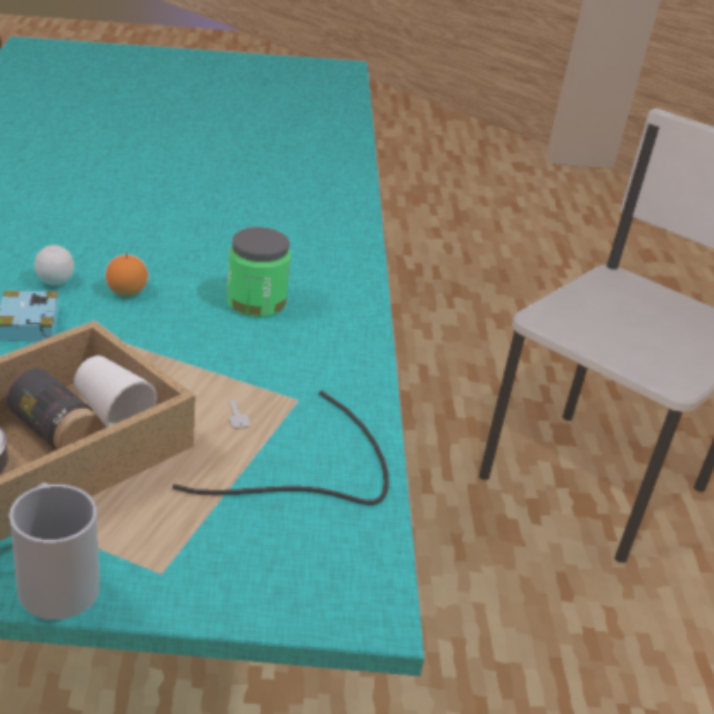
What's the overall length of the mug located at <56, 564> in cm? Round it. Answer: That's around 13 centimetres.
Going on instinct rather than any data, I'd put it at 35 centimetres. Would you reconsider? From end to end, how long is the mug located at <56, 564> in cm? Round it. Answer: Approximately 13 centimetres.
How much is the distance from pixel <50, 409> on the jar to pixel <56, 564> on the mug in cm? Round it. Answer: Around 26 centimetres.
